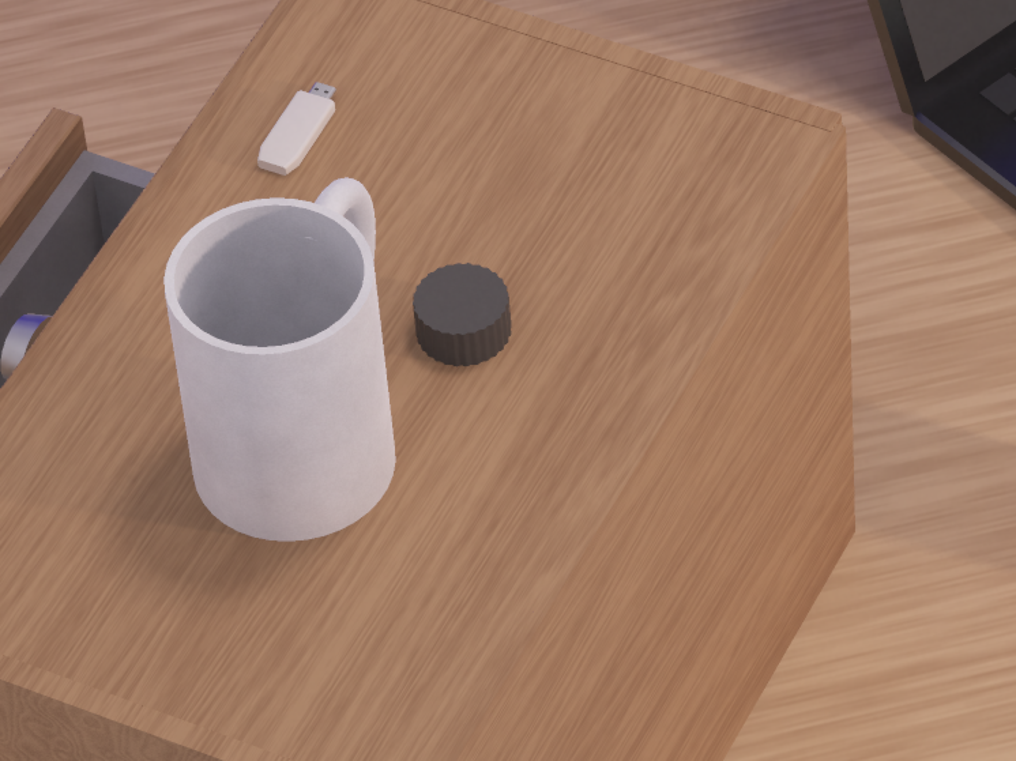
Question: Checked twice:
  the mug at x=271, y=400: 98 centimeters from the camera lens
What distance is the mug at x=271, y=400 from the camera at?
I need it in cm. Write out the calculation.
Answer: Distance from the camera = 98.0 cm (your figure)
So the depth is 98.0 cm.
